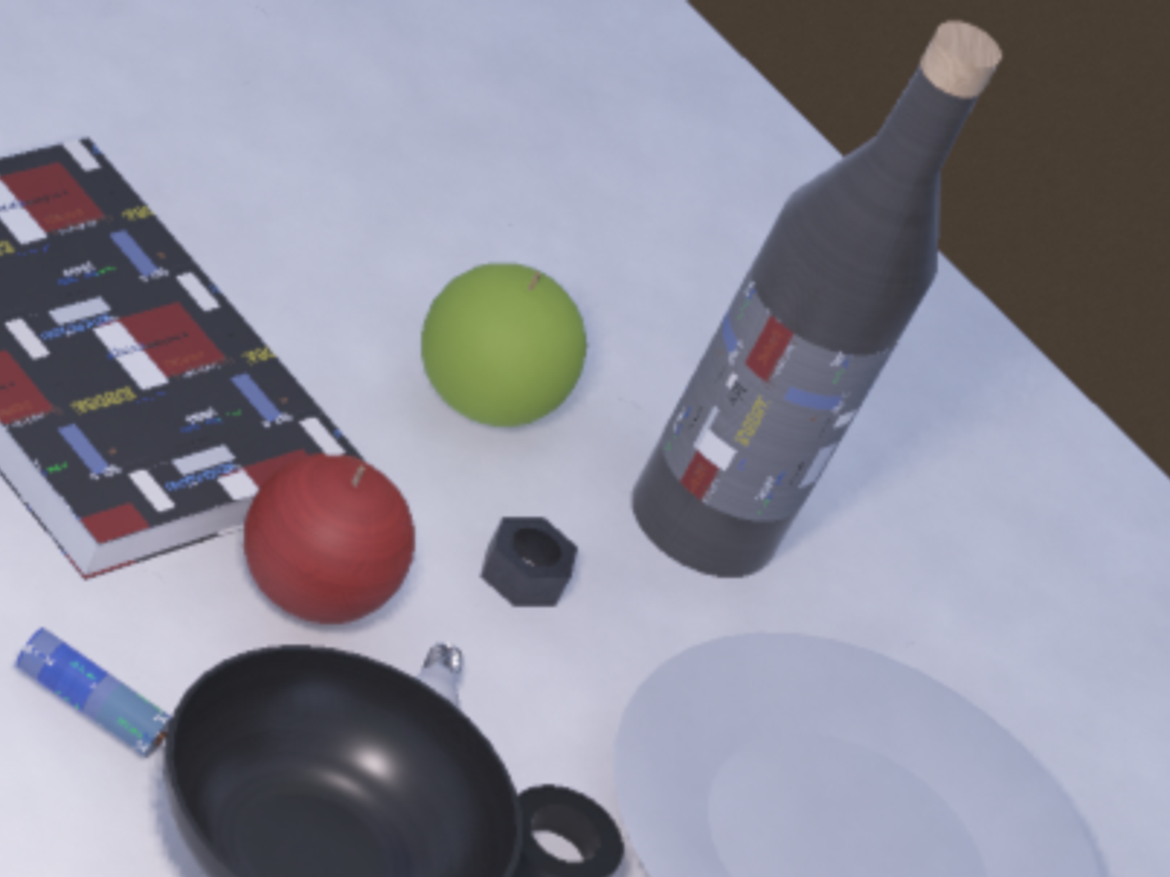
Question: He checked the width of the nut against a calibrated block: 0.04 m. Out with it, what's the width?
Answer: 0.04 m, as you mentioned.

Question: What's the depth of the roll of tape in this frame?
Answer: It's 1.76 m away.

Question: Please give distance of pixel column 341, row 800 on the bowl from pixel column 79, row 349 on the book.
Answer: It comes to 0.27 m.

